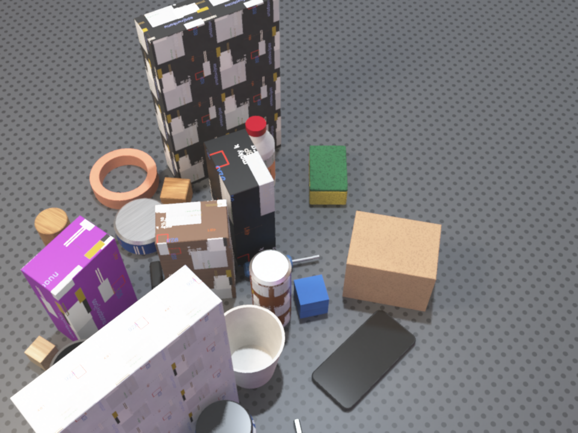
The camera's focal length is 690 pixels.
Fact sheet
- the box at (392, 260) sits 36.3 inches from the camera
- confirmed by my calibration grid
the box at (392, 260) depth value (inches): 36.3
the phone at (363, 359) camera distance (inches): 36.6
